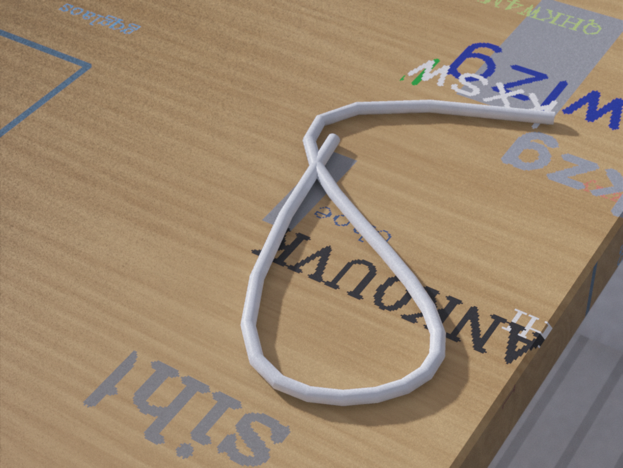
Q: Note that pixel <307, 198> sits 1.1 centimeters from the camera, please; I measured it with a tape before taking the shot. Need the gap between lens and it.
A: That 1.1 centimeters doesn't fit this picture. I'd estimate 44.9 centimeters.
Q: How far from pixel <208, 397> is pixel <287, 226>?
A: 8 centimeters
